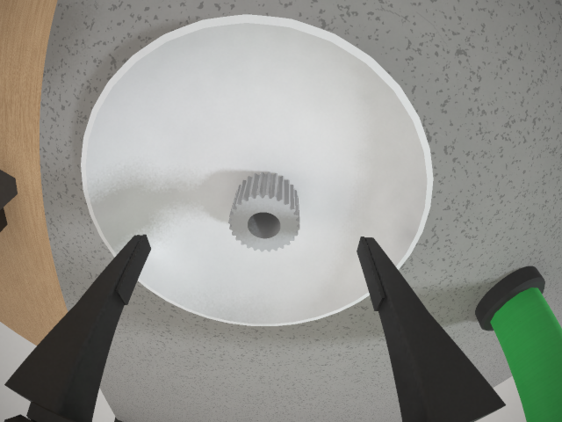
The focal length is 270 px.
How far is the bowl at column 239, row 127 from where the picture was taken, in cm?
Approximately 12.8 centimeters

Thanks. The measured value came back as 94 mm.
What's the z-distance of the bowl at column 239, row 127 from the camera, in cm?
9.4 centimeters

